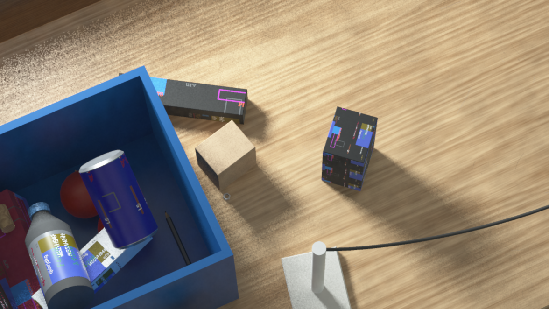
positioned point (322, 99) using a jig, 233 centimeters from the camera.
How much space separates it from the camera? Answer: 233 centimeters
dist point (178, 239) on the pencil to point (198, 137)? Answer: About 17 centimeters
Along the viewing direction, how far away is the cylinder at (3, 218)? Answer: About 216 centimeters
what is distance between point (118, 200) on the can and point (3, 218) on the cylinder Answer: About 21 centimeters
